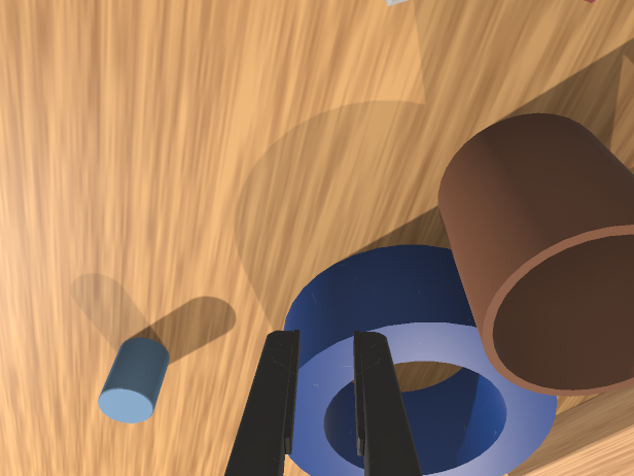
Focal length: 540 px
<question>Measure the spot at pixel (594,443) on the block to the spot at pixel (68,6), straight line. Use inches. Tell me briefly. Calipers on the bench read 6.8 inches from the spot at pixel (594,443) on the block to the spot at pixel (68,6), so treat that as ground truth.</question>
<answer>I get 6.8 inches.</answer>
